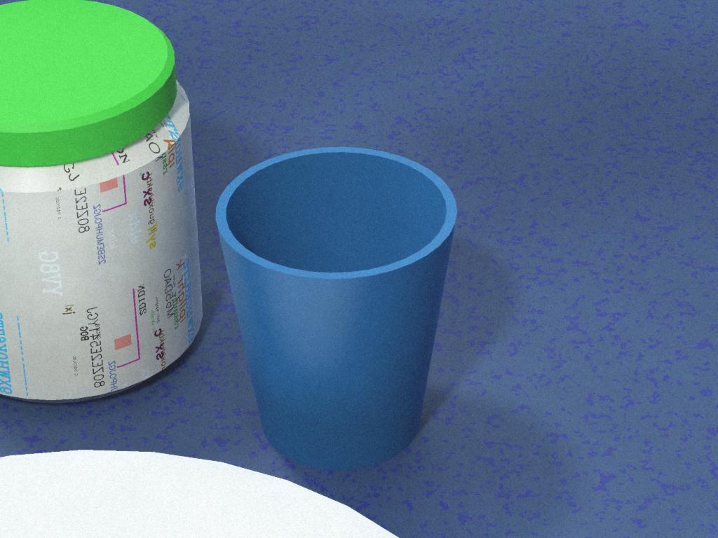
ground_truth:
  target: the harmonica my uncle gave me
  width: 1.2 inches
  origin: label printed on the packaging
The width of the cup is 2.4 inches.
